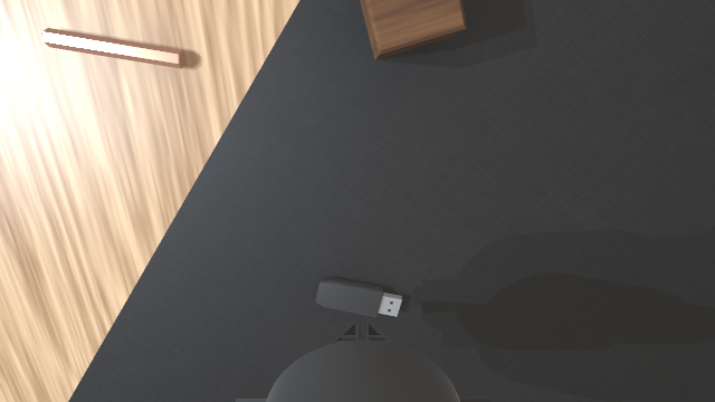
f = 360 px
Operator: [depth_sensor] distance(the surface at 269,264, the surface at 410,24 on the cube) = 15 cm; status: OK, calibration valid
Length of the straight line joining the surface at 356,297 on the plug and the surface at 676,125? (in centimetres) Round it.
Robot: 20 cm
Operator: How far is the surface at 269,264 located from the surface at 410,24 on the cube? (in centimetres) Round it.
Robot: 15 cm
